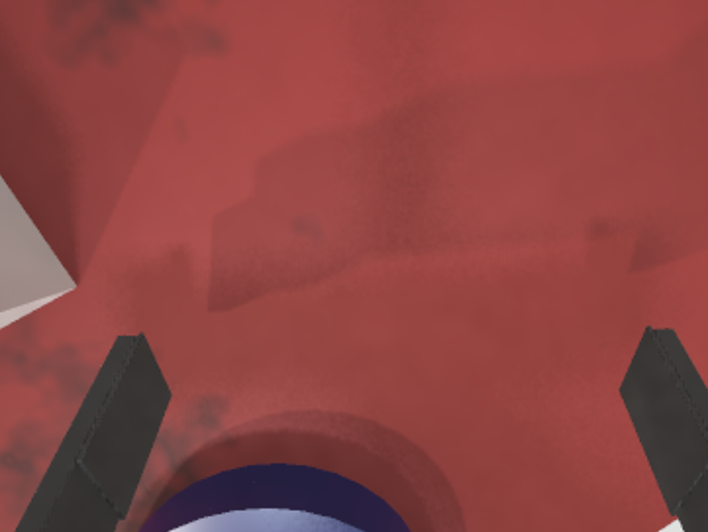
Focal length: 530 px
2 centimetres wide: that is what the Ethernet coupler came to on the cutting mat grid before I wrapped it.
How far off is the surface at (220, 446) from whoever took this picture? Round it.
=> about 15 centimetres
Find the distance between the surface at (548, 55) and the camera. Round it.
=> about 14 centimetres
